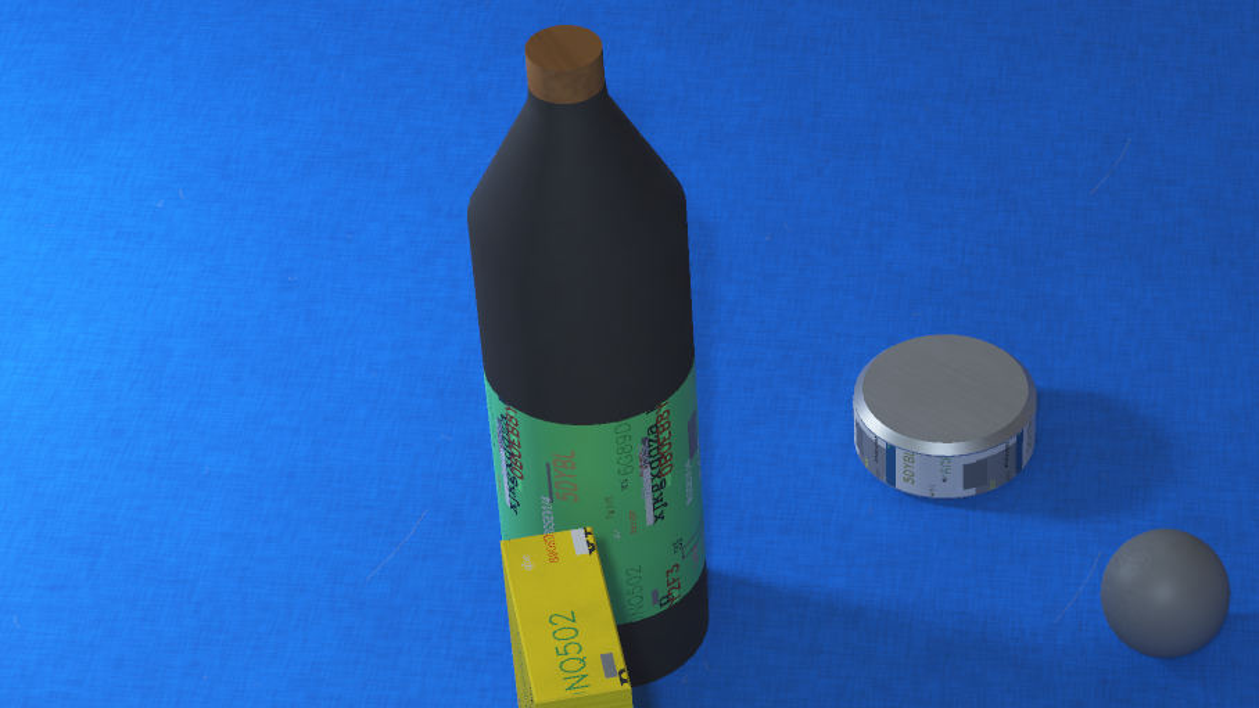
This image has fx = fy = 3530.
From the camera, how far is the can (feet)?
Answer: 5.3
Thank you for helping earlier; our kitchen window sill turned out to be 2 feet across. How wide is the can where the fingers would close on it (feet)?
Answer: 0.3
